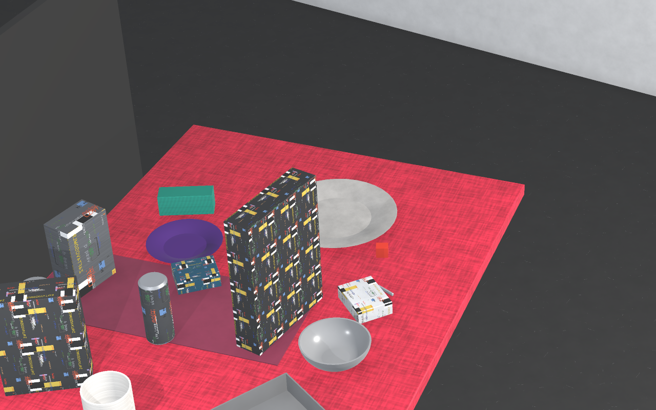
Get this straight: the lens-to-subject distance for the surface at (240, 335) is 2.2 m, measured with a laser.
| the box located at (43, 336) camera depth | 2.1 m |
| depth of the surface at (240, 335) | 2.2 m |
